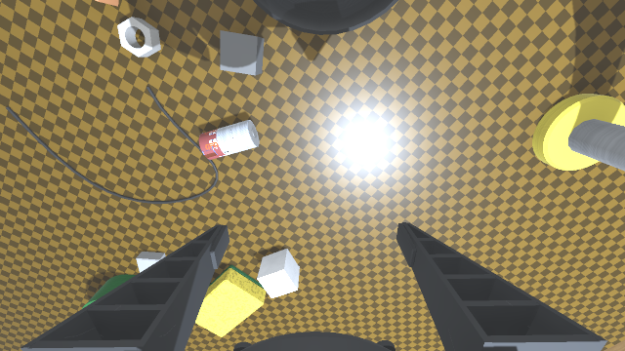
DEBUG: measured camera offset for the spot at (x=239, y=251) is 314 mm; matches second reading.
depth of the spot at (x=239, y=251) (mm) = 314
